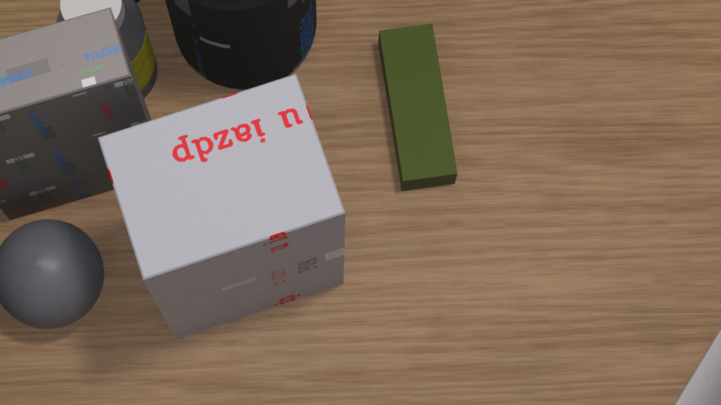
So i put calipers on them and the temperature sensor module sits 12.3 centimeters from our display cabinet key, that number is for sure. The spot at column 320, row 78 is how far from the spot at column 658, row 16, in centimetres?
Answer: 19.2 centimeters
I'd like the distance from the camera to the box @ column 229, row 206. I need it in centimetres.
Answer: 72.4 centimeters
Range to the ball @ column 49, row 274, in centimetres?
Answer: 82 centimeters
